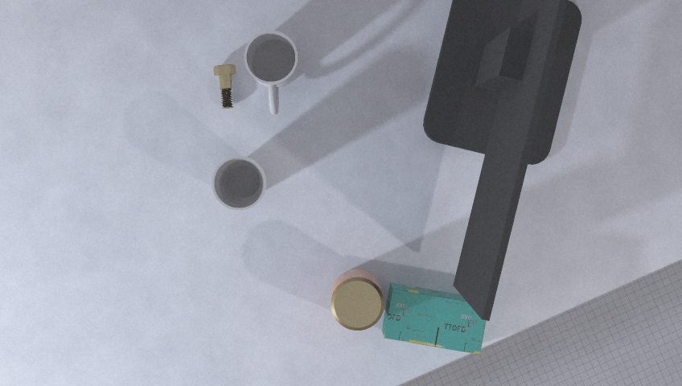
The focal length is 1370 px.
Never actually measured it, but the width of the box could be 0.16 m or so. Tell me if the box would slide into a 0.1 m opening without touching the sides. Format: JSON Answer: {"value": true}
